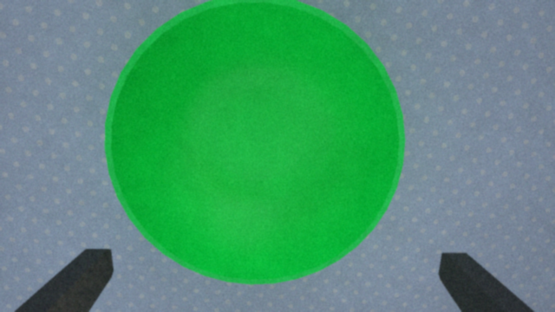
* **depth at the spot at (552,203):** 9 in
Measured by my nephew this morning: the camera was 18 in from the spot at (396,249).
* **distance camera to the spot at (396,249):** 18 in
